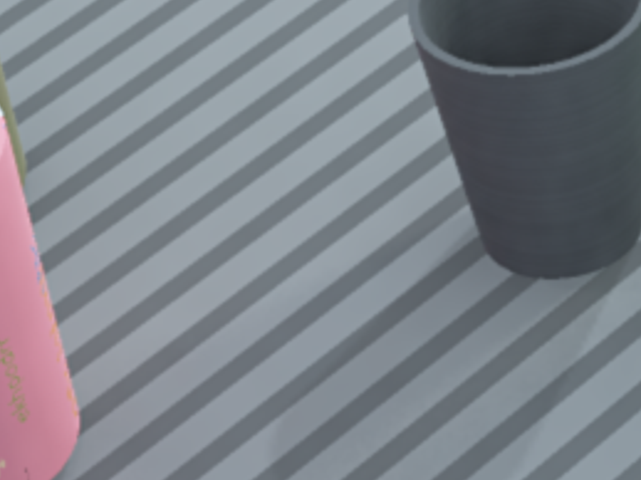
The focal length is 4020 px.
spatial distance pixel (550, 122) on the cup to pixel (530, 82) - 0.017 meters.
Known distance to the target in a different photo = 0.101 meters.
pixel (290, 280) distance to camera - 1.187 meters.
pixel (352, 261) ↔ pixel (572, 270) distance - 0.068 meters.
